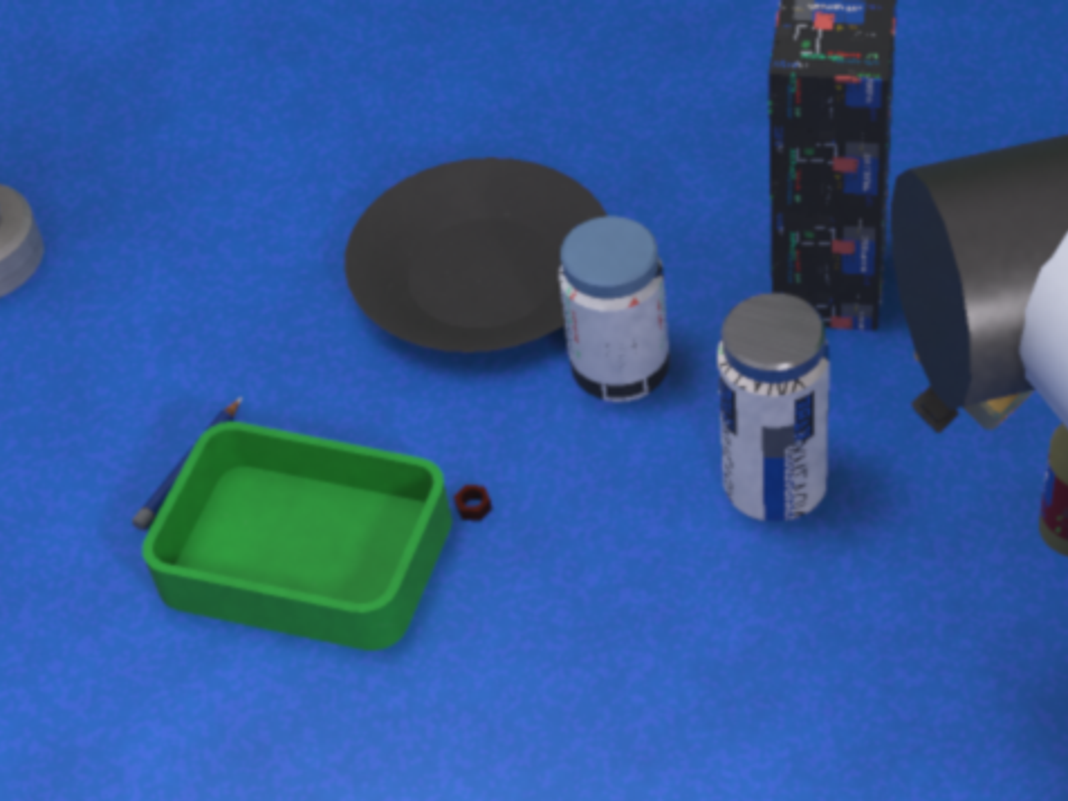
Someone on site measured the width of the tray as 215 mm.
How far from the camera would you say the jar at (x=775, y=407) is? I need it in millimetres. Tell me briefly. The distance from the camera to the jar at (x=775, y=407) is 1596 mm.
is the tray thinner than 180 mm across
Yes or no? no
